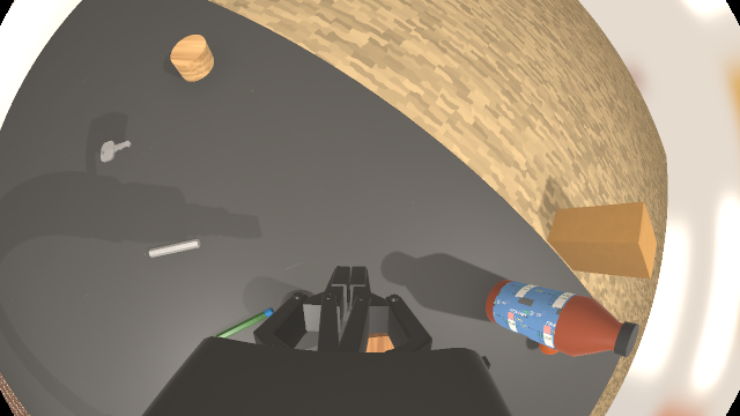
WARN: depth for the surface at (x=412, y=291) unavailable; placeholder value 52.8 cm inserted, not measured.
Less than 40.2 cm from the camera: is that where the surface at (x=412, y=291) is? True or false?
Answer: true
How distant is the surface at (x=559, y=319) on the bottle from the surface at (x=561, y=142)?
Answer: 164.2 cm
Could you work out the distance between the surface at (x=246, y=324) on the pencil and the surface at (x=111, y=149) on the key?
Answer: 25.7 cm
